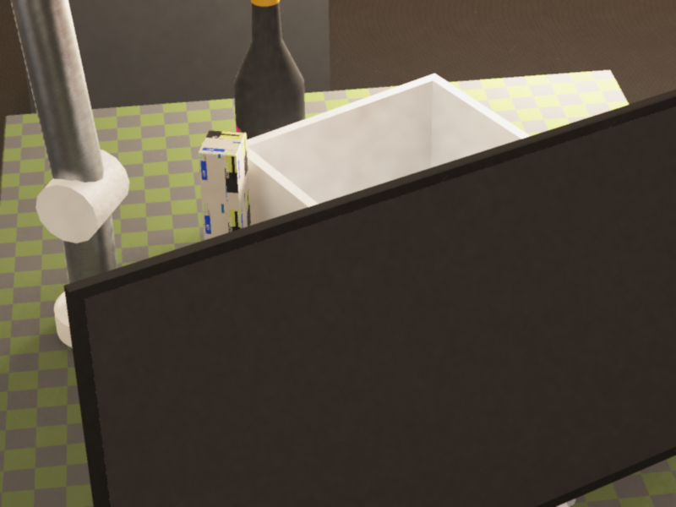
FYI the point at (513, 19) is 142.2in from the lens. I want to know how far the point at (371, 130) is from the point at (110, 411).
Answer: approximately 31.3in
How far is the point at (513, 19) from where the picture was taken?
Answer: 142.2in
